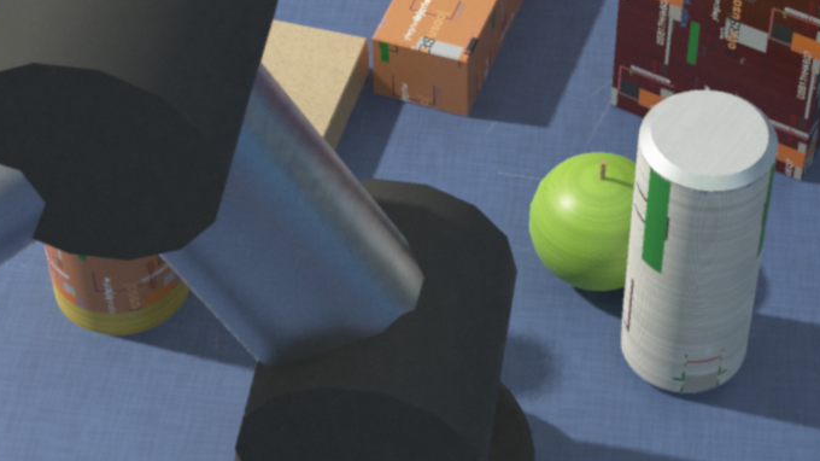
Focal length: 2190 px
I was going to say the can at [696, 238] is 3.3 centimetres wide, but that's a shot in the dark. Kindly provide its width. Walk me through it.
Depth ~ 86.3 cm
Endpoints: (630, 233), (761, 249)
Span in the image = sqrt((761 - 630)**2 + (249 - 233)**2) = 132 px
Physical span = depth * span in the image / focal length = 86.3 * 132 / 2190 = 5.2 cm
